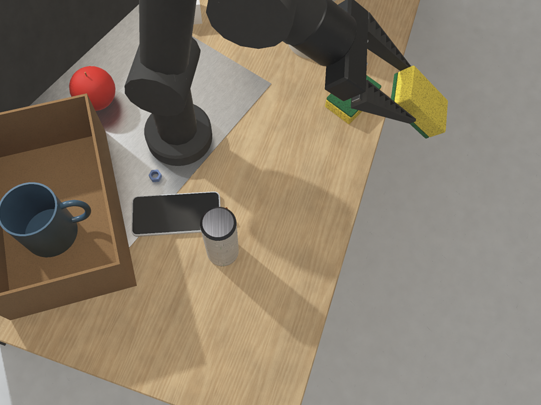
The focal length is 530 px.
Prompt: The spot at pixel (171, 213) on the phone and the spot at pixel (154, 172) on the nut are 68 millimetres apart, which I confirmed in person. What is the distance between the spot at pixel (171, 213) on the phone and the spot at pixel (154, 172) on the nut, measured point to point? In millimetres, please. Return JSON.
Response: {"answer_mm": 68}

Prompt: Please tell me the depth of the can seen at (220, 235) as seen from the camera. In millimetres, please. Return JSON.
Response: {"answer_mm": 598}

